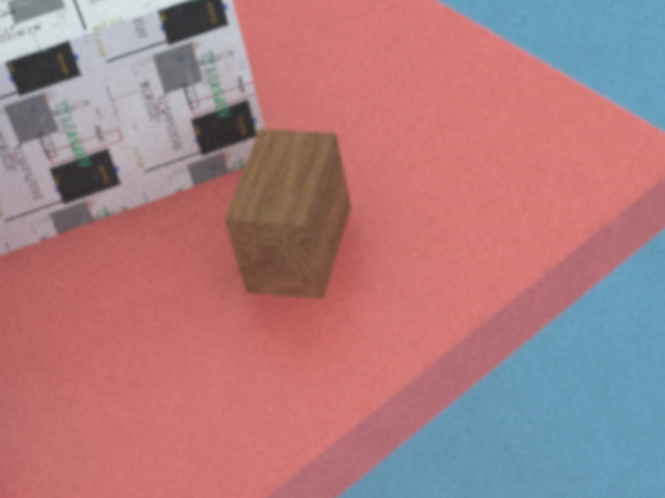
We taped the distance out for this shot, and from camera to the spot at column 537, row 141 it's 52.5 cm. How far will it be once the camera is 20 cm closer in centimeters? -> 32.5 cm.
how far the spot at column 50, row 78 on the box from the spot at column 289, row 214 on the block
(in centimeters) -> About 9.3 cm.
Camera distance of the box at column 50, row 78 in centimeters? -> About 48.2 cm.
